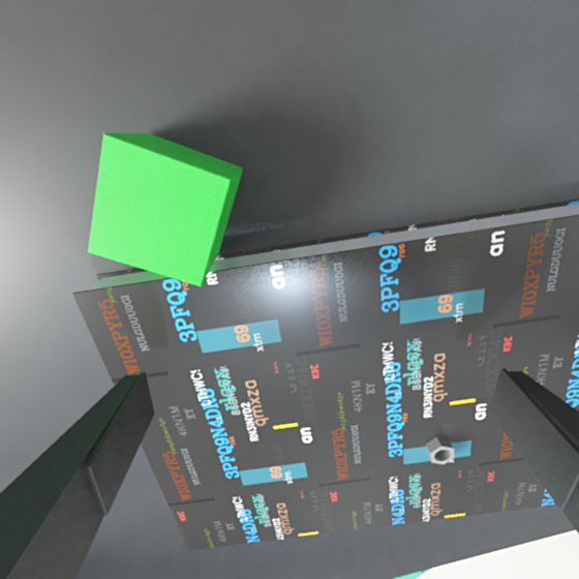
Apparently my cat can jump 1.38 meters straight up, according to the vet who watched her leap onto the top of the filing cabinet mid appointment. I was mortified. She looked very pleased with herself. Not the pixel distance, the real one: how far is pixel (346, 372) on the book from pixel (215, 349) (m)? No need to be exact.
0.05 meters.
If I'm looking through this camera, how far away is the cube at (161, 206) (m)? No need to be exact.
0.09 meters.
